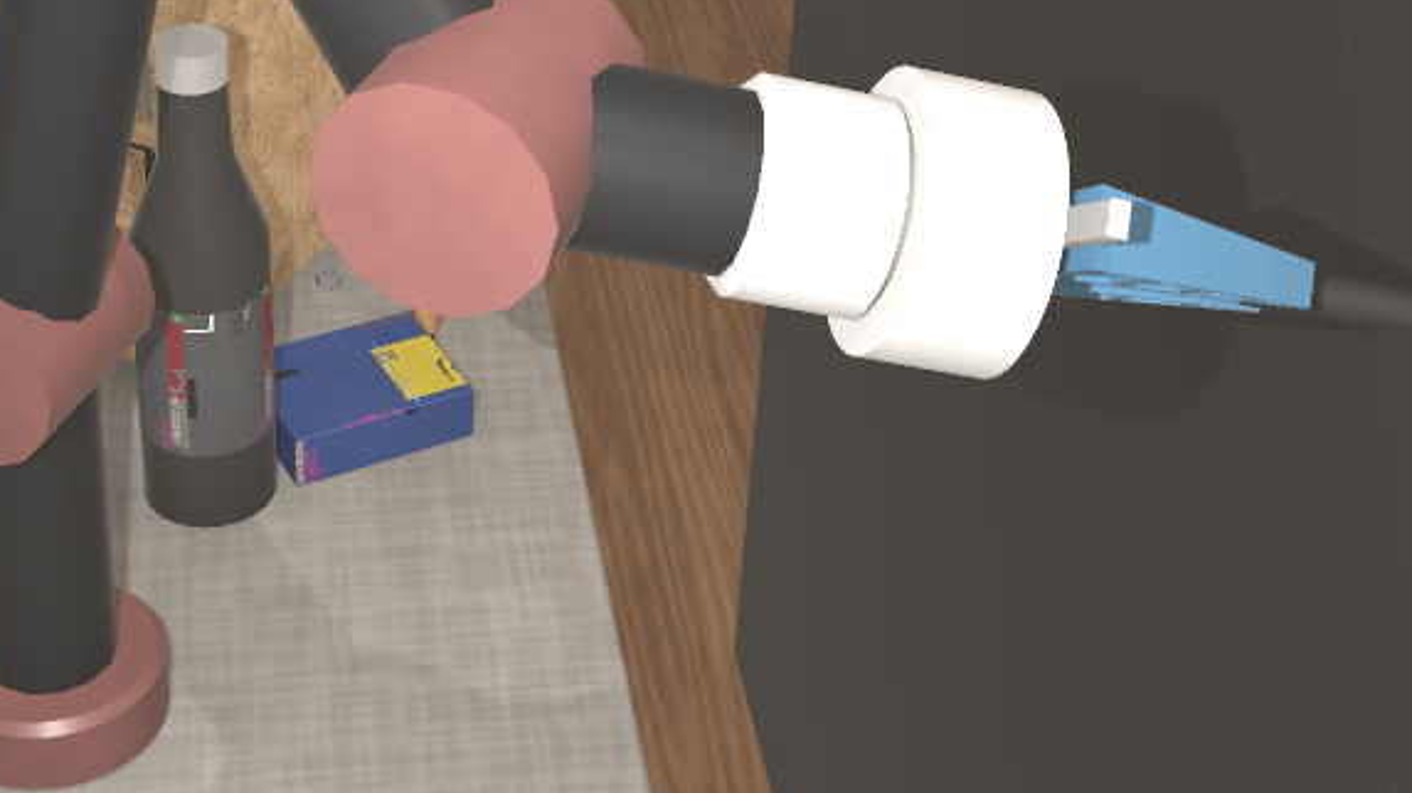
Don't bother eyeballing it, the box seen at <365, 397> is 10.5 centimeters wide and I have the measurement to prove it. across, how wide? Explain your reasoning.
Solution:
Physical span = 10.5 cm (as stated)
No estimate is needed, so the answer is 10.5 cm.
